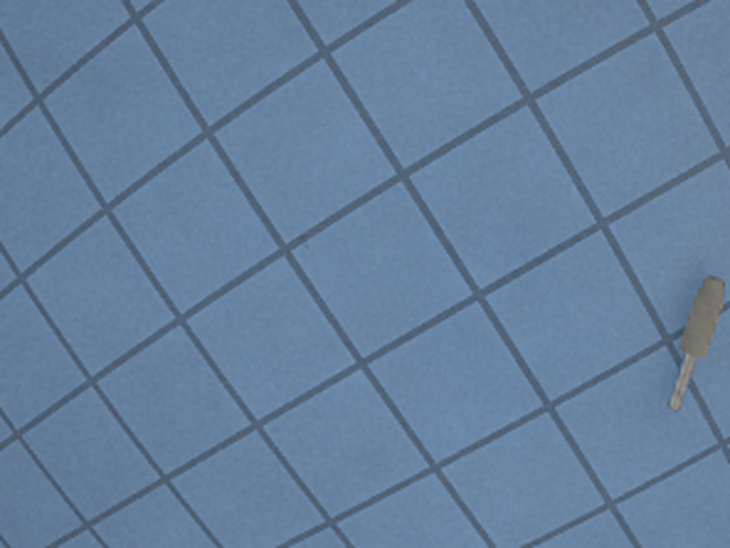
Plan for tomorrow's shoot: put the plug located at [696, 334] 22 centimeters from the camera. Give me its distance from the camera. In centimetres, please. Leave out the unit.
20.7
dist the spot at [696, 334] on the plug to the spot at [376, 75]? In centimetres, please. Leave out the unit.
11
